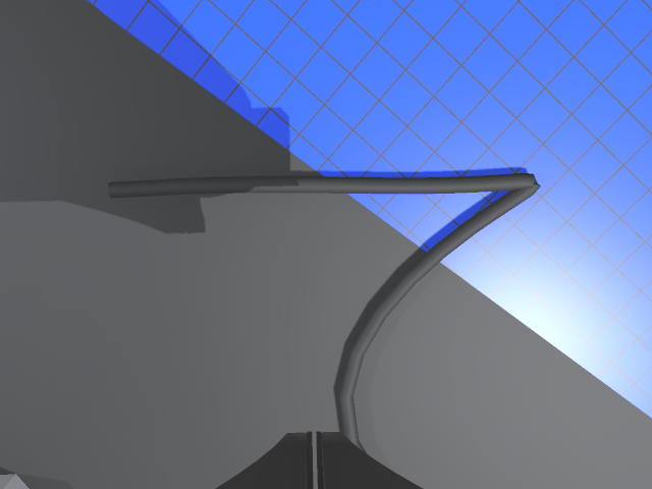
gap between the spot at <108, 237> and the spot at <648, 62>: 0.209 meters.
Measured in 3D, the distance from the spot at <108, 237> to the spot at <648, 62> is 0.209 meters.
